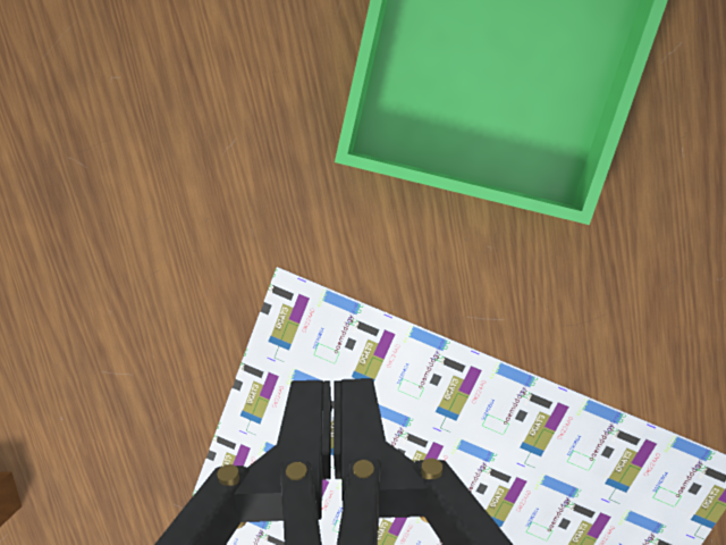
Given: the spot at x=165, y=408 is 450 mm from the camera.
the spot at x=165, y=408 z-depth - 450 mm.
